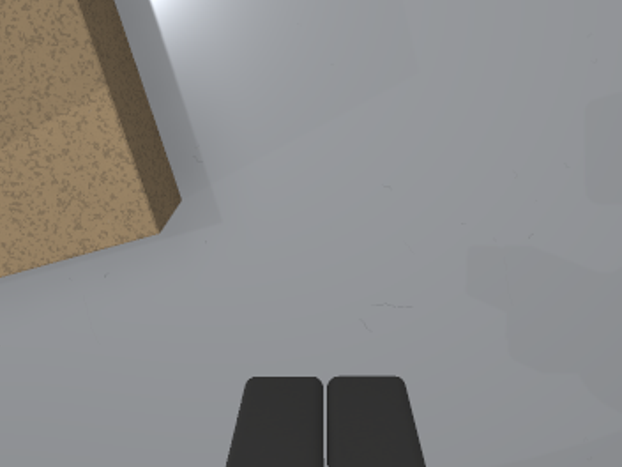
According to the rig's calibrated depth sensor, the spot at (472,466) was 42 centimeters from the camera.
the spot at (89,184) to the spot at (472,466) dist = 27 centimeters
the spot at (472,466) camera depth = 42 centimeters
